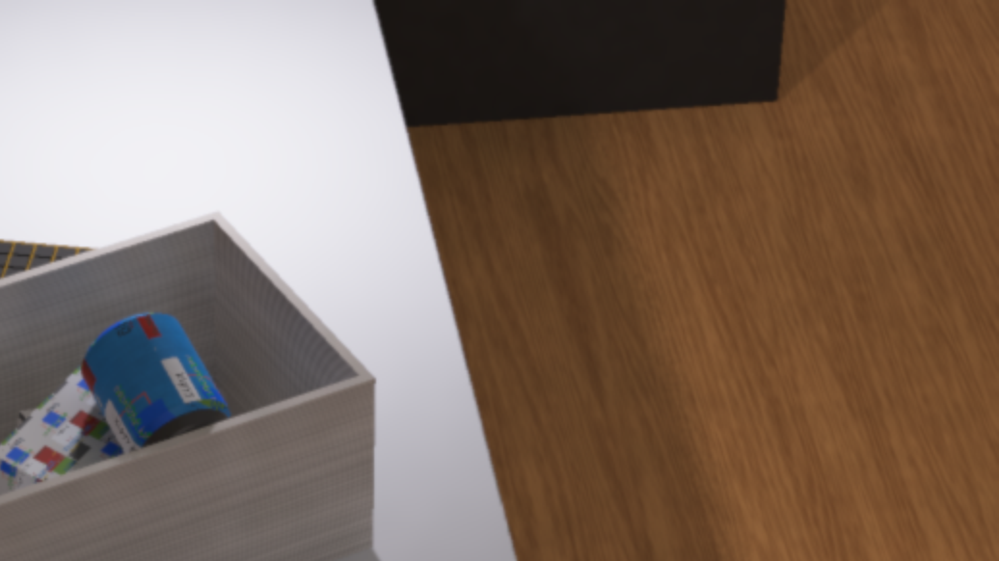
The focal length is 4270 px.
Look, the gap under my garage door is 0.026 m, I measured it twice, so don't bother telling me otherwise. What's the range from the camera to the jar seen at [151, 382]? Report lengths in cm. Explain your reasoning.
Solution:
Physical size: about 8.4 cm
Edge pixels: (102, 409), (197, 357)
Size in pixels = sqrt((197 - 102)^2 + (409 - 357)^2) = 108 px
Depth = focal length * physical size / size in pixels = 4270 * 8.4 / 108 = 332.1 cm
